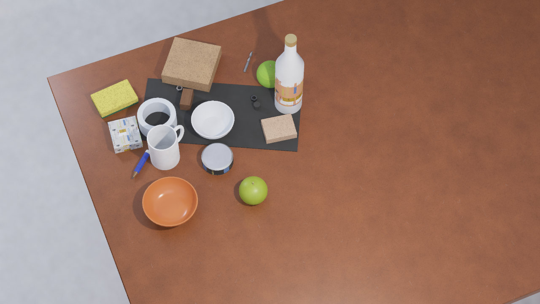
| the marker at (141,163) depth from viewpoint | 9ft |
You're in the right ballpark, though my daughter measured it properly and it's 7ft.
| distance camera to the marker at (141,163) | 7ft |
